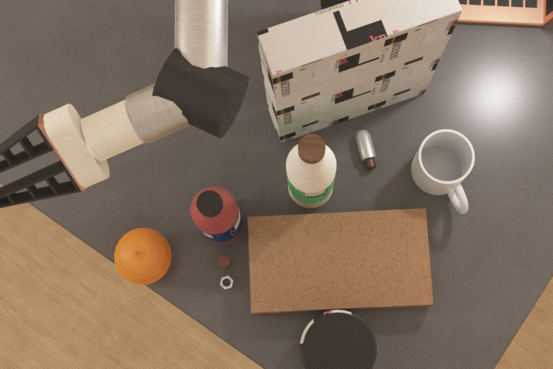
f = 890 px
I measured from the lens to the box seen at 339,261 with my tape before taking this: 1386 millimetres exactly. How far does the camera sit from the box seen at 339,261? 1386 millimetres
